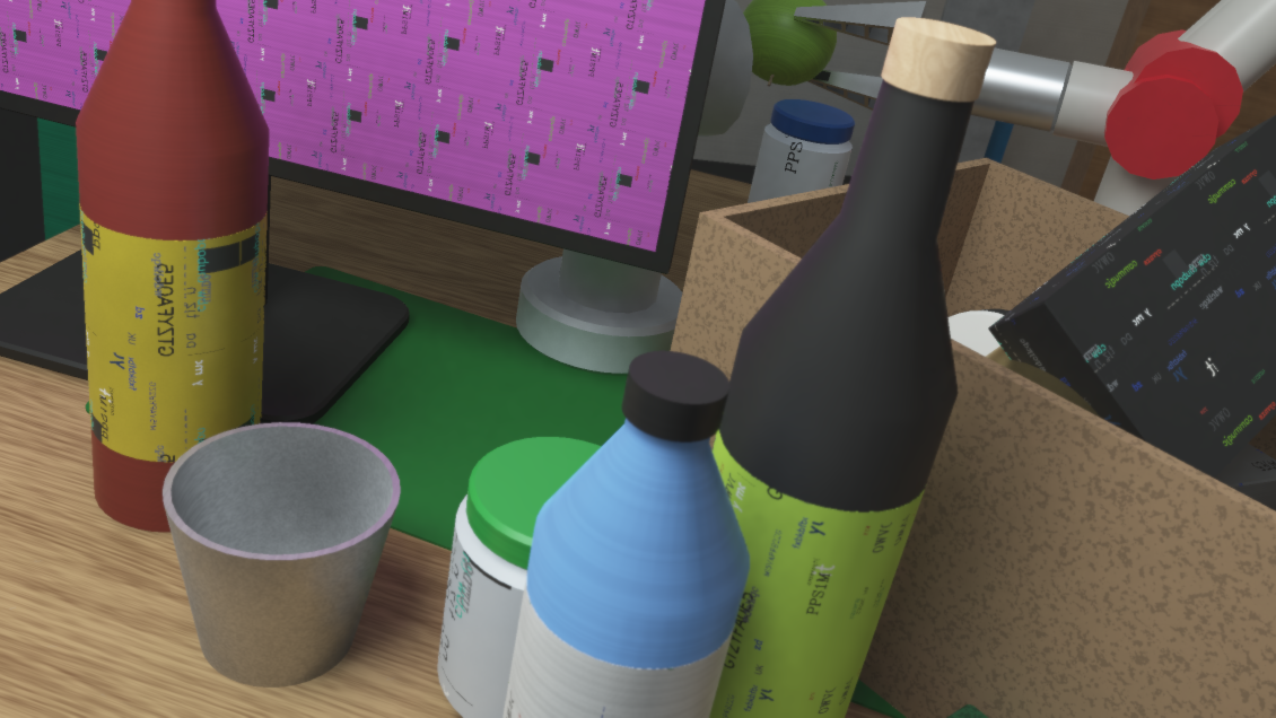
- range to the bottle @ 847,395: 36 cm
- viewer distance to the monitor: 60 cm
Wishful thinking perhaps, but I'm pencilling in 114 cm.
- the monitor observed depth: 60 cm
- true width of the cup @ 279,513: 8 cm
